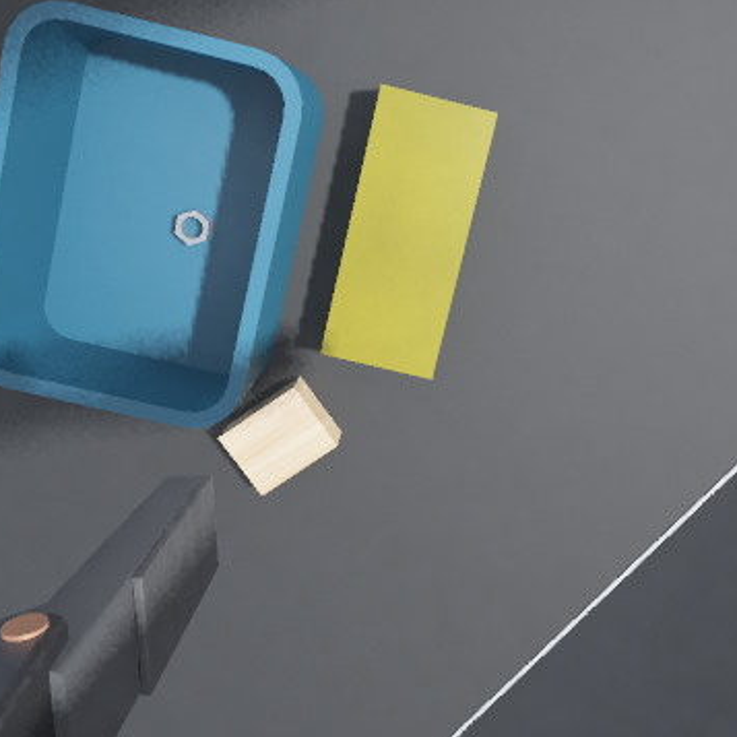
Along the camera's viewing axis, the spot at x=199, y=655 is 0.411 meters out.
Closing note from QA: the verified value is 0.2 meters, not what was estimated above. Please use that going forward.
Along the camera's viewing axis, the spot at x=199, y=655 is 0.2 meters out.
